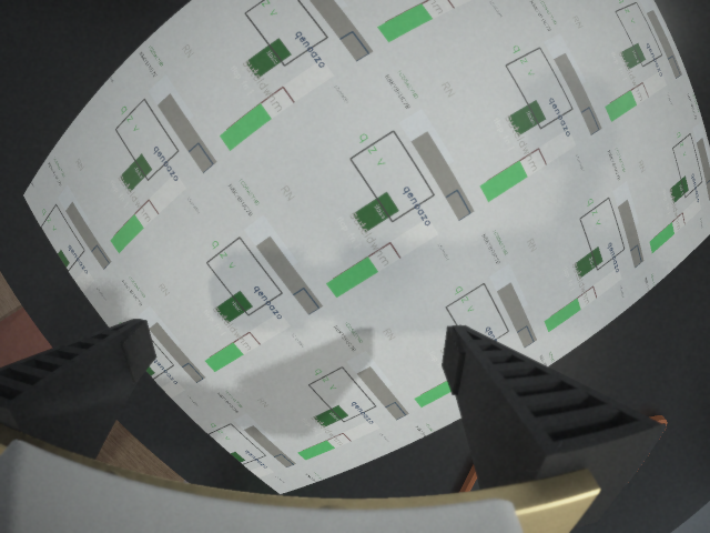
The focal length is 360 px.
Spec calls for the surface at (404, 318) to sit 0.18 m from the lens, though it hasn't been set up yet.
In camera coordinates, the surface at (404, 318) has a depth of 0.14 m.
